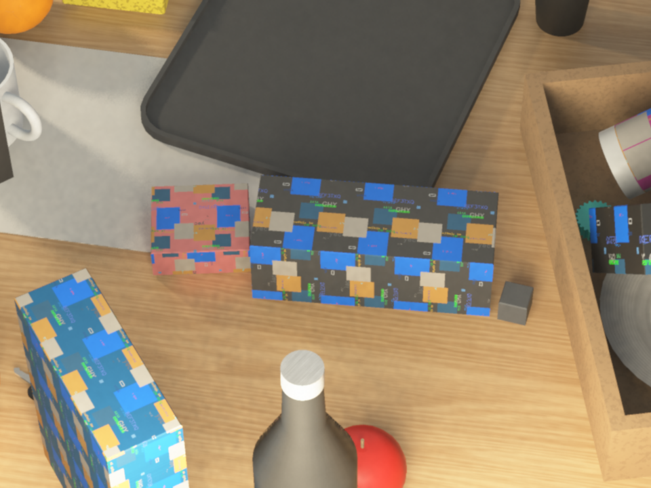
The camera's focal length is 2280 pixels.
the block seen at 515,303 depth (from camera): 1.9 m
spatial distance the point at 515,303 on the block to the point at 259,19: 0.4 m
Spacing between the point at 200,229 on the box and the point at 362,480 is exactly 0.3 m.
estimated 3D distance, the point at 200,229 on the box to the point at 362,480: 0.3 m
